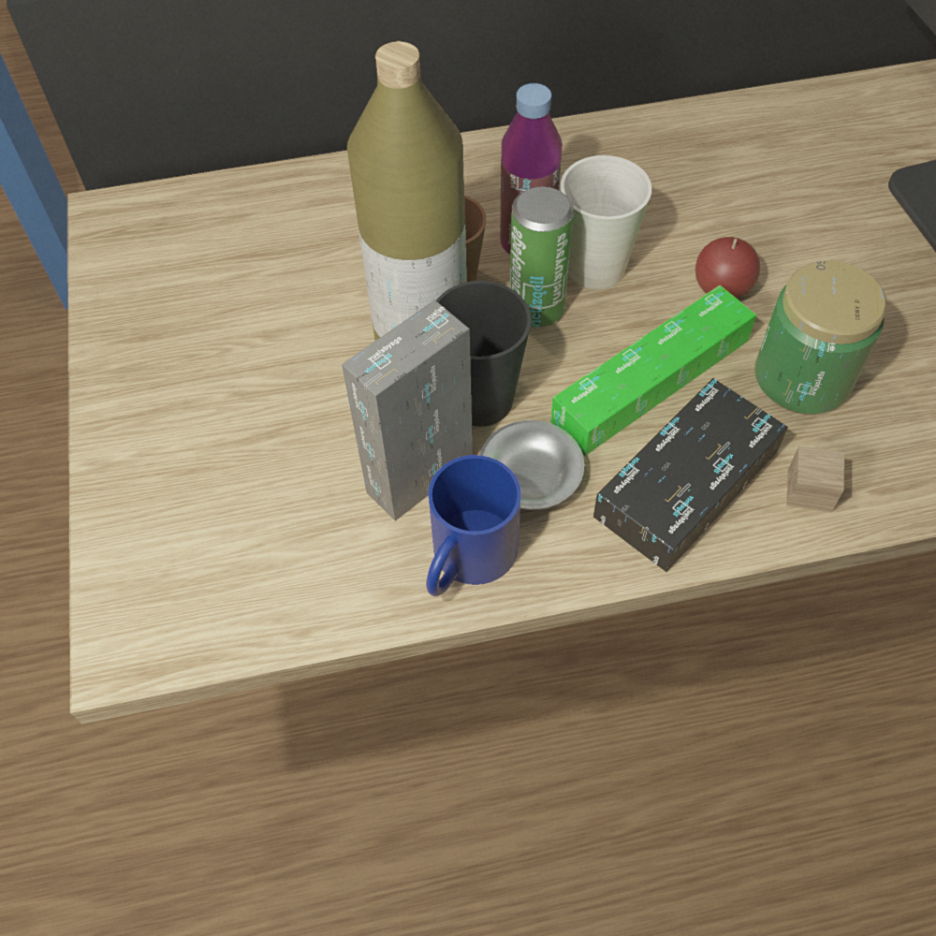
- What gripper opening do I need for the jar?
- 87 mm
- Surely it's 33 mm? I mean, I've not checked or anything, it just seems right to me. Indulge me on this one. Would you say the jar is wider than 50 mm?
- yes
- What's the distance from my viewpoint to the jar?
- 844 mm
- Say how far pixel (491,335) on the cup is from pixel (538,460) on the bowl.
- 118 mm
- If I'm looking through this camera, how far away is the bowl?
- 903 mm
